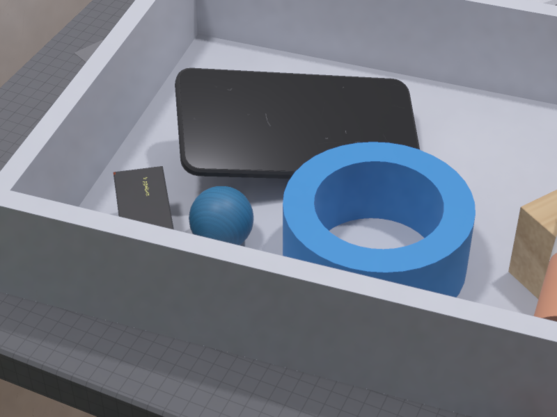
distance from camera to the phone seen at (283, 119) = 75.5 centimeters
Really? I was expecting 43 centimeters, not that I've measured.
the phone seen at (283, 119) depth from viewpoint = 75.5 centimeters
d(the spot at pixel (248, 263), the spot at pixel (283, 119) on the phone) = 16.9 centimeters
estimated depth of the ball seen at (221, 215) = 69.3 centimeters
